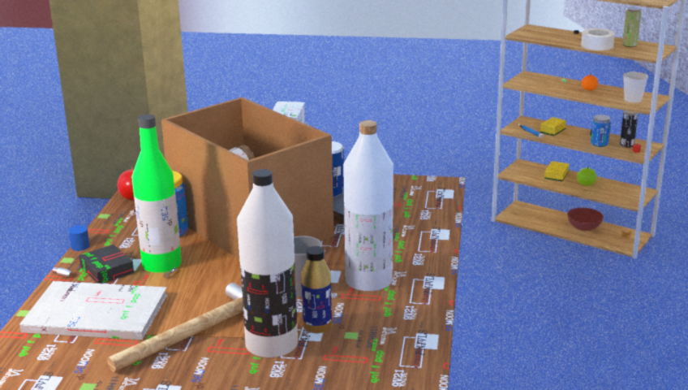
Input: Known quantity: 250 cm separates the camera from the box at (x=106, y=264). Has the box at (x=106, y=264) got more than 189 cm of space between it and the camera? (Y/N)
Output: Y
